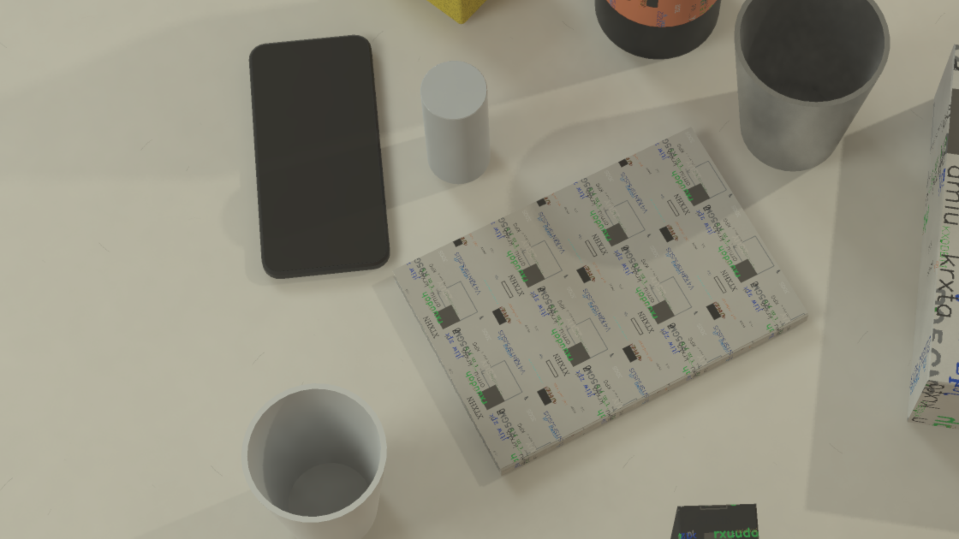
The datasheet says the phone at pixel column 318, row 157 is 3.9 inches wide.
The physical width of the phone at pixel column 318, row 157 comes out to 3.9 inches.
